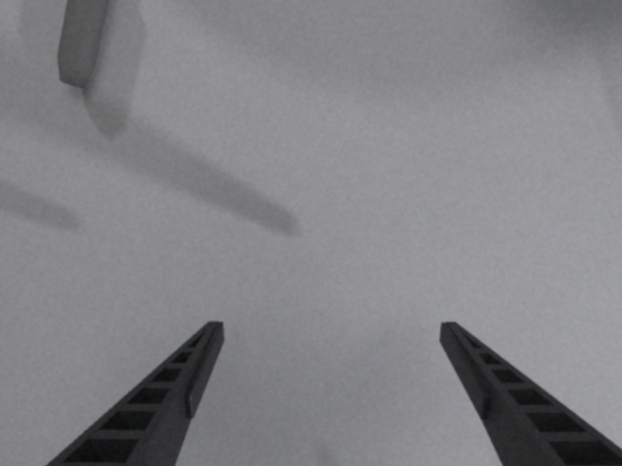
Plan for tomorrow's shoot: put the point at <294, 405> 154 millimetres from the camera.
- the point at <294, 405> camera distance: 169 millimetres
